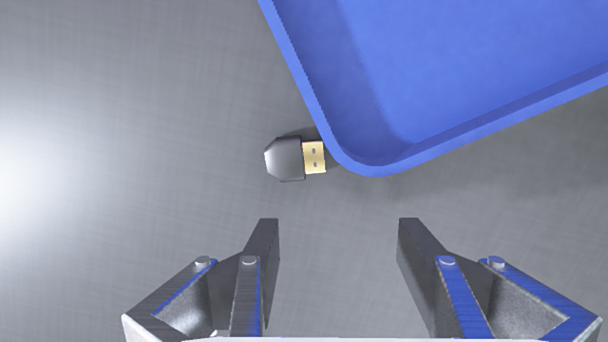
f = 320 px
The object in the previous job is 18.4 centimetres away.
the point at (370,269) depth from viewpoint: 18.3 centimetres
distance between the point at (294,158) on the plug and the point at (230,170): 3.8 centimetres
